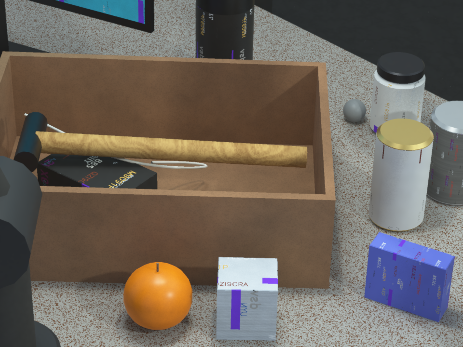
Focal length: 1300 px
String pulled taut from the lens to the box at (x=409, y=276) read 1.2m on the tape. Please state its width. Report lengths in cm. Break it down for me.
Distance from the camera = 120.0 cm (your figure)
Edge pixels: (367, 264), (449, 290)
Span in the image = √((449 − 367)² + (290 − 264)²) = 86 px
Real span = distance from the camera × span in the image ÷ focal length = 120.0 × 86 ÷ 1300 = 7.9 cm
